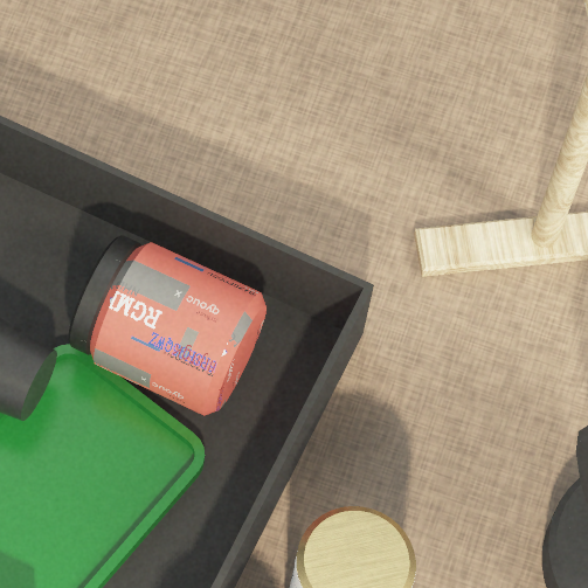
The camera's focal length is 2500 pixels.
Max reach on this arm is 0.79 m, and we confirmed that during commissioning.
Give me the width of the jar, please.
0.11 m
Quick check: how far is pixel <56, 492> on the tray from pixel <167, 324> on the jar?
0.13 m
